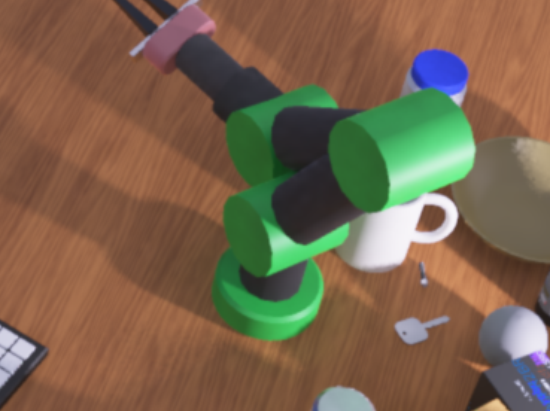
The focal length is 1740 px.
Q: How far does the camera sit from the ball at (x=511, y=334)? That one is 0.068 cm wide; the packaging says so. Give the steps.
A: 0.068 cm can't be right, so I'll go by the picture.
Real span ≈ 6.0 cm
Edges: (478, 342), (541, 324)
Span in the image = √((541 − 478)² + (342 − 324)²) = 66 px
Depth = focal length × real span / span in the image = 1740 × 6.0 / 66 = 158.2 cm
